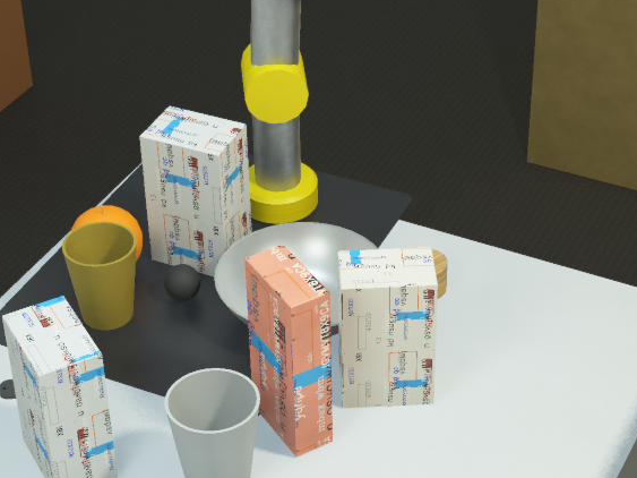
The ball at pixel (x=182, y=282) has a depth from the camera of 1.75 m.
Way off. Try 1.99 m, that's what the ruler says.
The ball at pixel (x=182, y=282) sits 1.99 m from the camera.
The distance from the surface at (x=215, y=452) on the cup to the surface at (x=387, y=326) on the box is 0.24 m.
